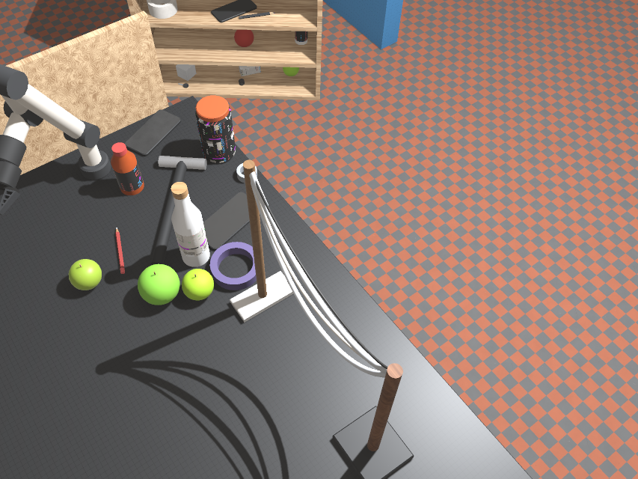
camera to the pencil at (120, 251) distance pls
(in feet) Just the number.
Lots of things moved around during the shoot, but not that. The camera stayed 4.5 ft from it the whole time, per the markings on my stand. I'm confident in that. 4.5
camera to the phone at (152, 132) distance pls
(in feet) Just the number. 5.2
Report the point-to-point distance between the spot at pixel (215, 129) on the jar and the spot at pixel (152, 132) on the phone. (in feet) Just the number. 0.7
